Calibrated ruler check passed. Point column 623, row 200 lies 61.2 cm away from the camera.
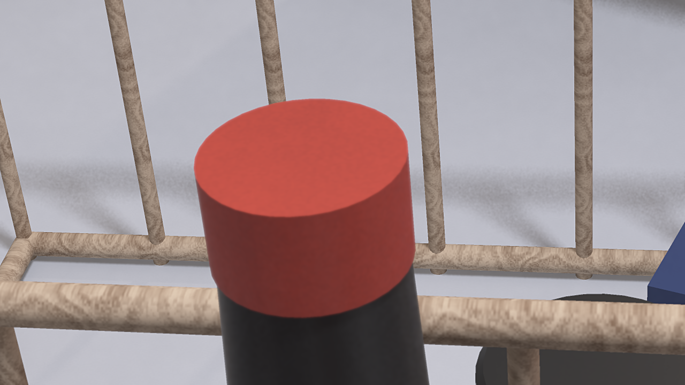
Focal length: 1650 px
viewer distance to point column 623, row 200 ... 61.2 cm
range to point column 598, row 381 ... 38.9 cm
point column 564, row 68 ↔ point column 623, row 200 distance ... 10 cm
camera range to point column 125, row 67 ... 55.6 cm
